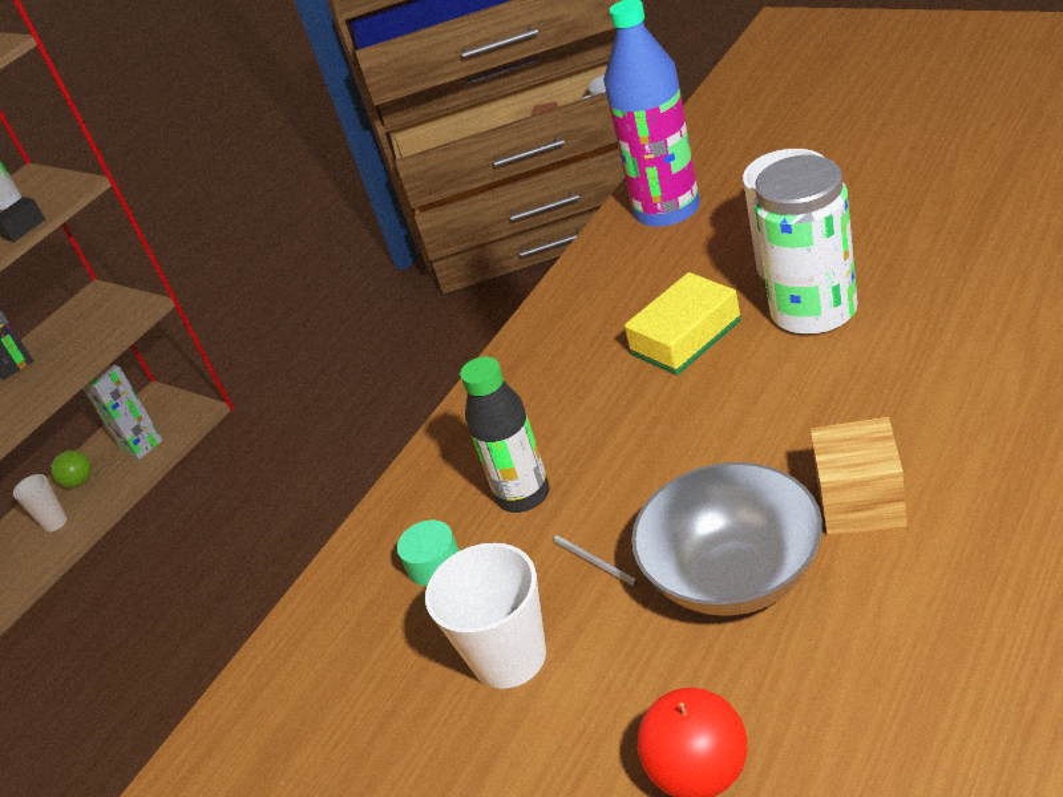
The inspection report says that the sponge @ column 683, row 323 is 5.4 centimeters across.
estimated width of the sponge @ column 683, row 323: 5.4 centimeters
